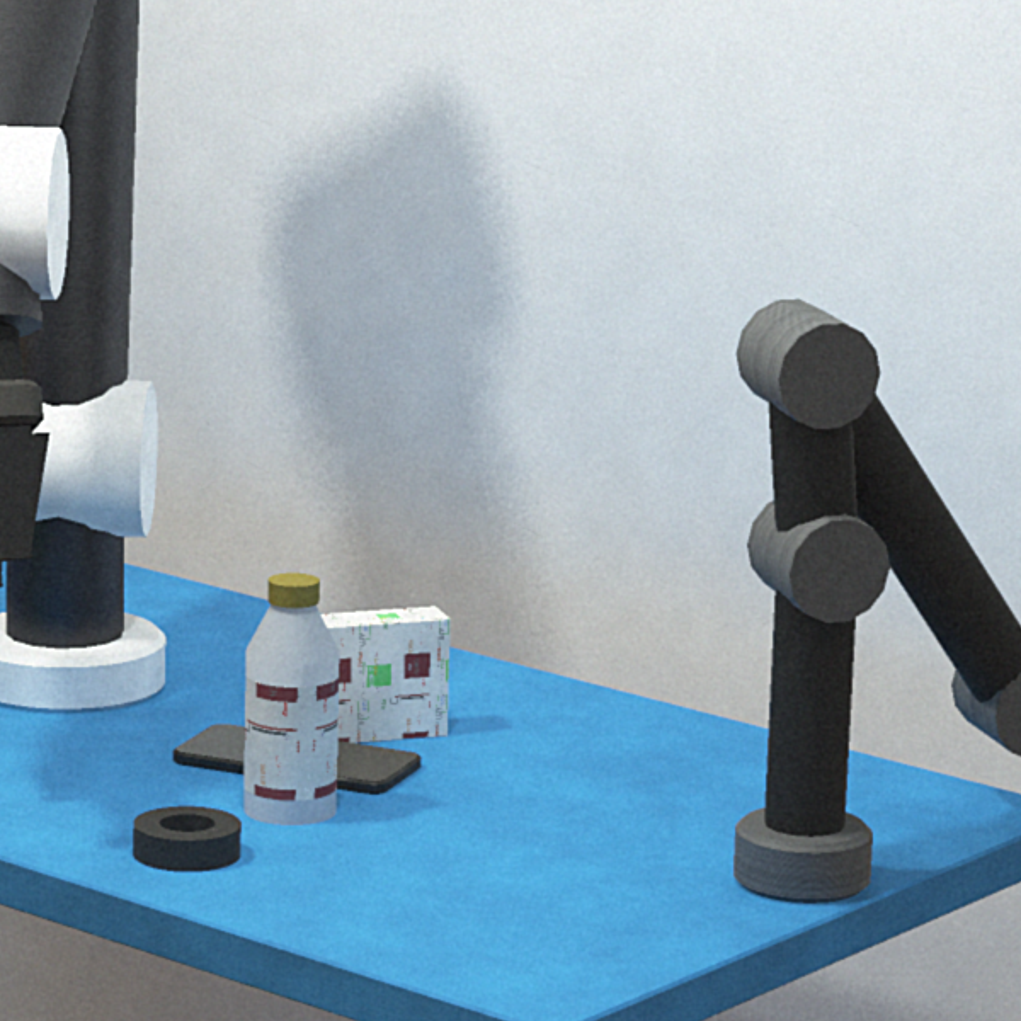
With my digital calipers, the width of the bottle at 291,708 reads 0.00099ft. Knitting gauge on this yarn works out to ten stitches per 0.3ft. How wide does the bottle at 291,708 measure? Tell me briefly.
About 0.2ft, going by the photo. Is 0.00099ft a typo?

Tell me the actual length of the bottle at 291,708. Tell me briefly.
It's 0.5ft long.

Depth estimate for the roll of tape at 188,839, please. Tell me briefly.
I'd say 8.6ft.

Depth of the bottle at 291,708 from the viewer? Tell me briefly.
Somewhere near 8.8ft.

